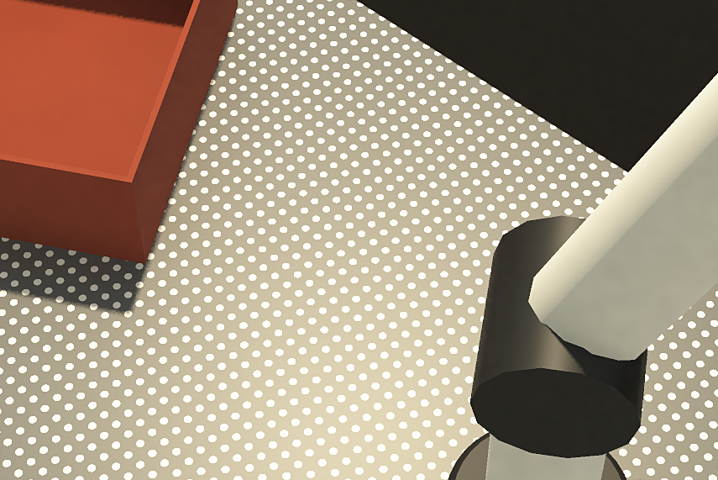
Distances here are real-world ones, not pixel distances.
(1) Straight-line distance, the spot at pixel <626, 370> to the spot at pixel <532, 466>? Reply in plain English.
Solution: Going straight from the spot at pixel <626, 370> to the spot at pixel <532, 466> covers 3.8 in.
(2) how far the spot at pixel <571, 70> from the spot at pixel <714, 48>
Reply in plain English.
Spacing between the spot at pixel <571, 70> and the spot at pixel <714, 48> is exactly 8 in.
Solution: Going straight from the spot at pixel <571, 70> to the spot at pixel <714, 48> covers 8 in.
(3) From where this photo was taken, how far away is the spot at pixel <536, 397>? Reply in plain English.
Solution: The distance between the lens and the spot at pixel <536, 397> is 33.3 in.
